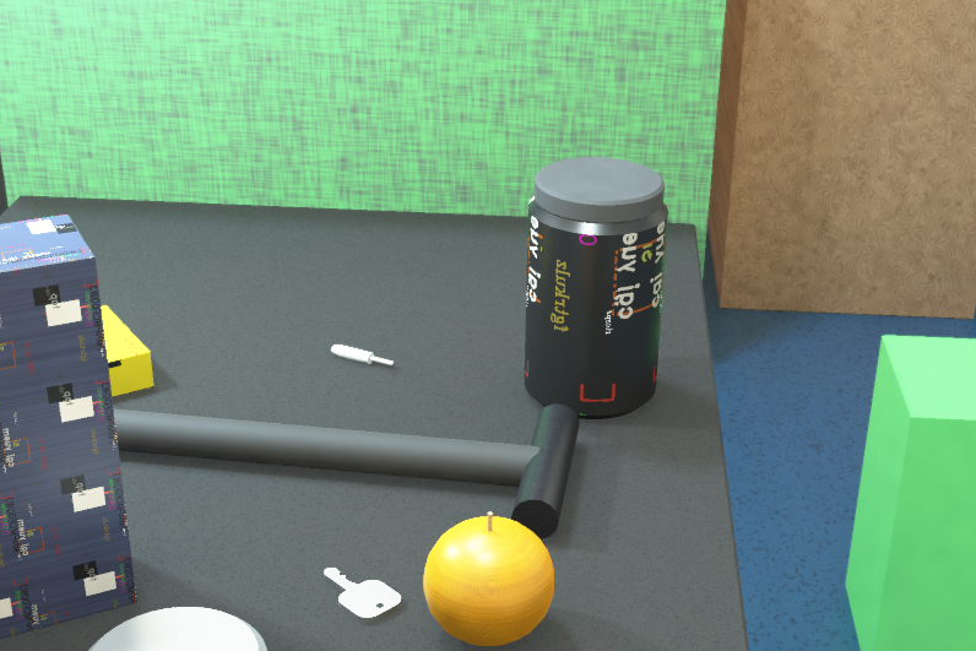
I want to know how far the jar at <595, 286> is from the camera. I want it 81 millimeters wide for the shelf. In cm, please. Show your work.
Actual span ≈ 8.6 cm
Endpoints: (527, 284), (662, 291)
Apparent span = √((662 - 527)² + (291 - 284)²) = 135 px
Focal length ≈ 1470 px
Depth = focal length × actual span / apparent span = 1470 × 8.6 / 135 = 93.6 cm
